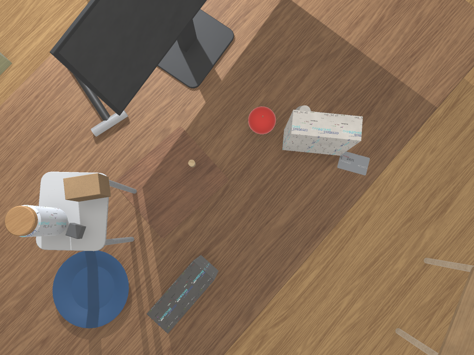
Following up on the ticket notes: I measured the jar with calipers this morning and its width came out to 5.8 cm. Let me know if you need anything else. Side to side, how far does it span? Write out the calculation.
Real size = 5.8 cm (your figure)
There's nothing to calculate: the width is 5.8 cm.
